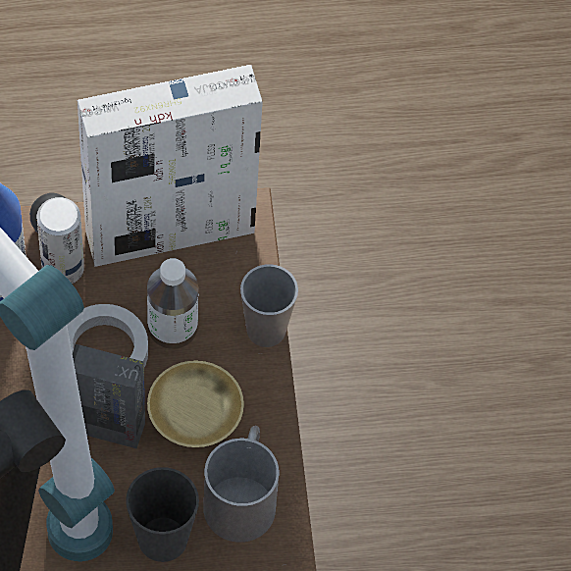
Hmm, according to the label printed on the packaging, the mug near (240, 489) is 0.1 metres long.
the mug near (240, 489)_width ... 0.07 metres
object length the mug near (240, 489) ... 0.1 metres
